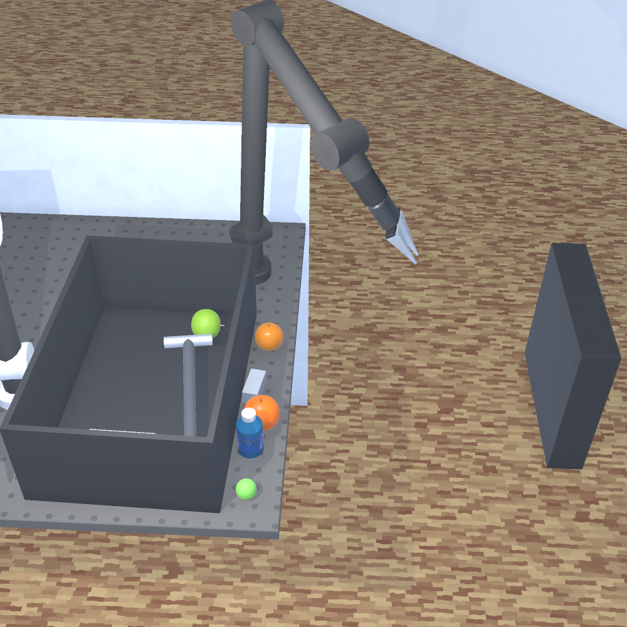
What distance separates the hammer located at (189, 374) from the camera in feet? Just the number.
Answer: 6
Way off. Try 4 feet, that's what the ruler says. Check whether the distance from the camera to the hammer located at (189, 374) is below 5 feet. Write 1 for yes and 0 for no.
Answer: 1
